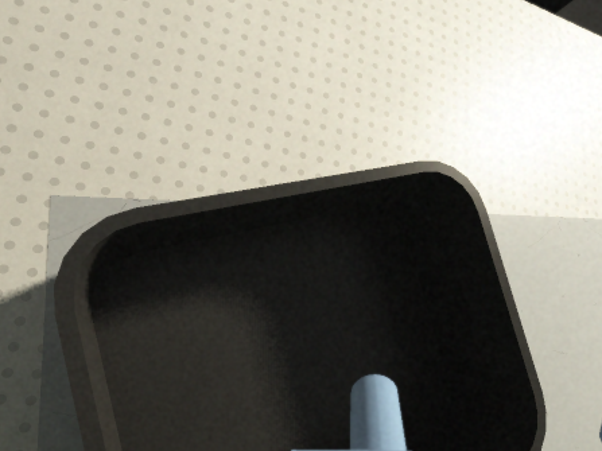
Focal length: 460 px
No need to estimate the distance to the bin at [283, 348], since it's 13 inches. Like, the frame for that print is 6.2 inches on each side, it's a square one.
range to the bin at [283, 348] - 13 inches
